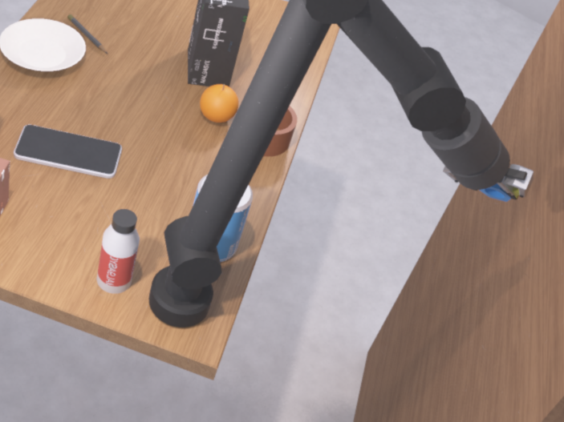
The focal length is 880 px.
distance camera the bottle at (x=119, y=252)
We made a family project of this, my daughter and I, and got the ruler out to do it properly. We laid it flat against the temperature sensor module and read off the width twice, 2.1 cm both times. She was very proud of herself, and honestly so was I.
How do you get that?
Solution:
True size: about 4.5 cm
Endpoints: (101, 247), (136, 254)
Size in the image = sqrt((136 - 101)^2 + (254 - 247)^2) = 36 px
Depth = focal length * true size / size in the image = 880 * 4.5 / 36 = 110.0 cm
